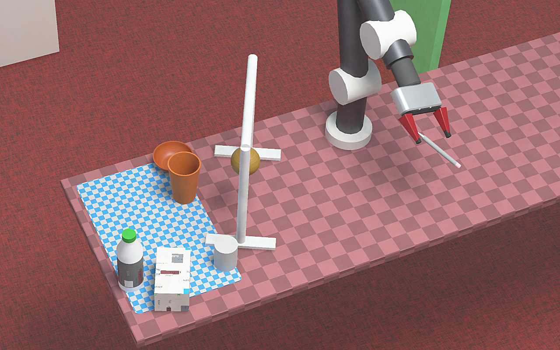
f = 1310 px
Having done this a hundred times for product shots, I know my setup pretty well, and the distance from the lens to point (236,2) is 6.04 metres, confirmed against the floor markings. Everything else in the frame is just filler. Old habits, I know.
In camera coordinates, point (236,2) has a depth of 6.04 metres.
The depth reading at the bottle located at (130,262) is 3.55 metres.
